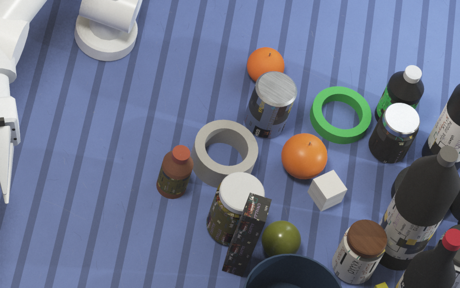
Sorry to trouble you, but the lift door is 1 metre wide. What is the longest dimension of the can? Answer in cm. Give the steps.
Distance from the camera ≈ 276.2 cm
Edge pixels: (259, 136), (282, 72)
Apparent span = √((282 - 259)² + (136 - 72)²) = 68 px
Focal length ≈ 1580 px
Actual span = distance from the camera × apparent span / focal length = 276.2 × 68 / 1580 = 11.9 cm
